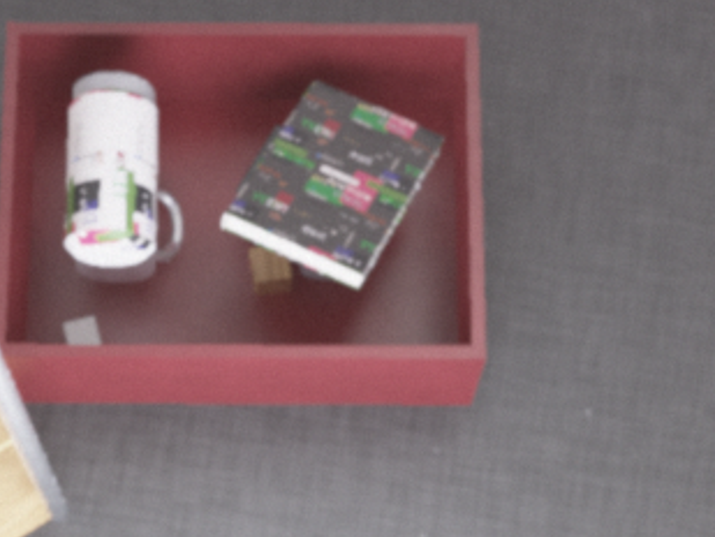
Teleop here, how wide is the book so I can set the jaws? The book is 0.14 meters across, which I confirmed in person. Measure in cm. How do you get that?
Actual span ≈ 14.0 cm (your figure)
There's nothing to calculate: the width is 14.0 cm.
